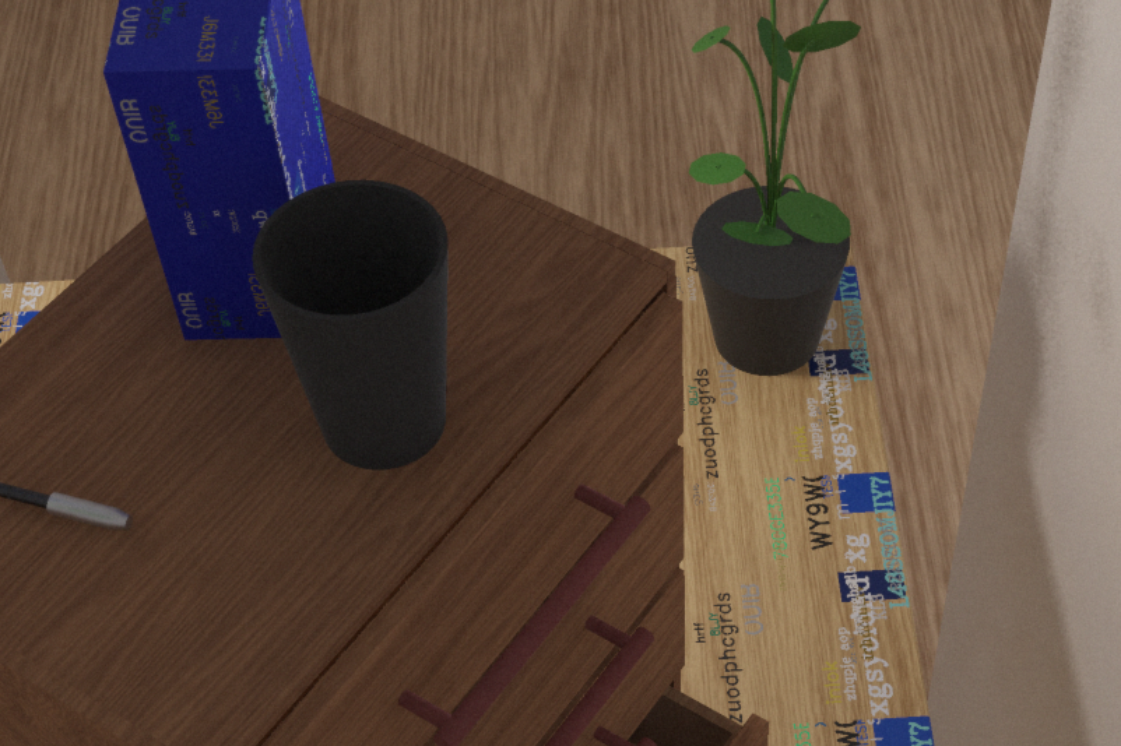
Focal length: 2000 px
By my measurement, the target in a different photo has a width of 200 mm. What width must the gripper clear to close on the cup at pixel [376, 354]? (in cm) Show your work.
Distance ~ 83.7 cm
Edges: (289, 356), (446, 290)
Span in the image = sqrt((446 - 289)**2 + (356 - 290)**2) = 170 px
Real span = distance * span in the image / focal length = 83.7 * 170 / 2000 = 7.1 cm
